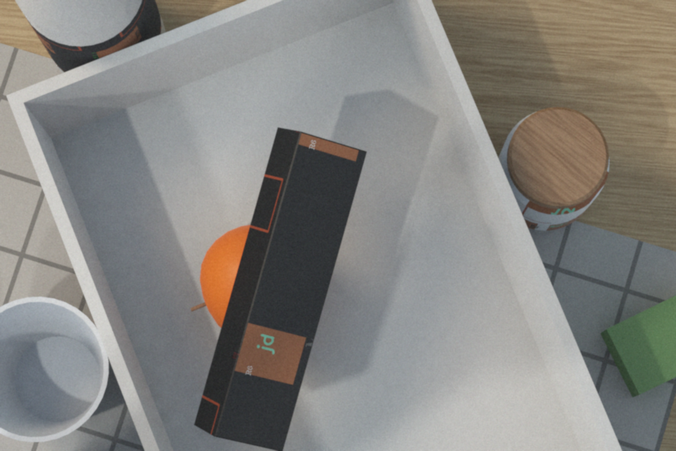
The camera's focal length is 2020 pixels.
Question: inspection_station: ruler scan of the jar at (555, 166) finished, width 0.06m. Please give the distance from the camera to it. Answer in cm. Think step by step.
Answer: Actual size = 6.0 cm, as given
Opposite edges: (510, 186), (606, 145)
Apparent size = sqrt((606 - 510)^2 + (186 - 145)^2) = 104 px
Depth = focal length * actual size / apparent size = 2020 * 6.0 / 104 = 116.5 cm
